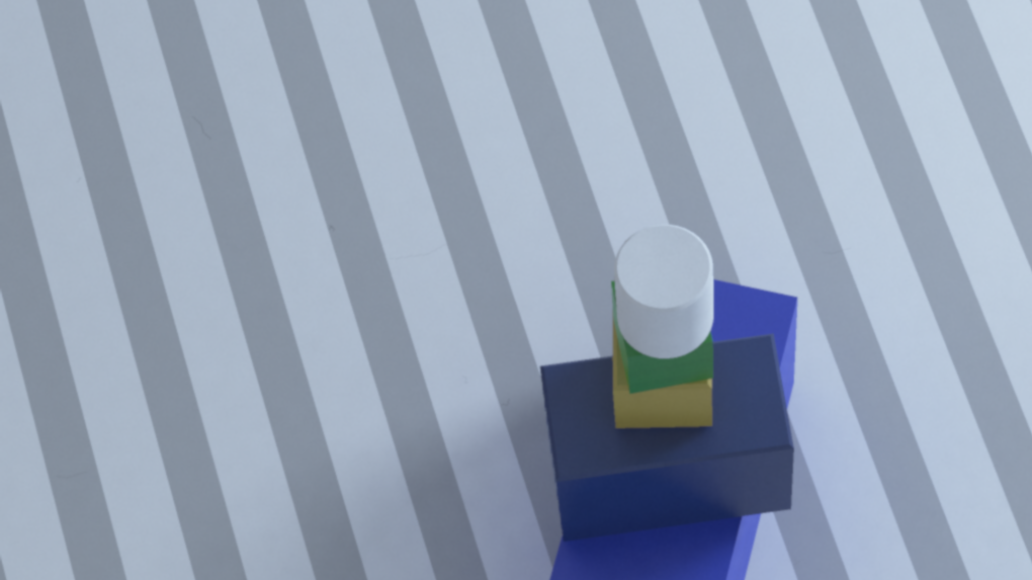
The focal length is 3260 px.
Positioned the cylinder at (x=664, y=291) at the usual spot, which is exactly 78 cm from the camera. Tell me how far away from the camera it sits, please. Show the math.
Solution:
Distance ≈ 78.0 cm (given)
No estimate is needed, so the answer is 78.0 cm.
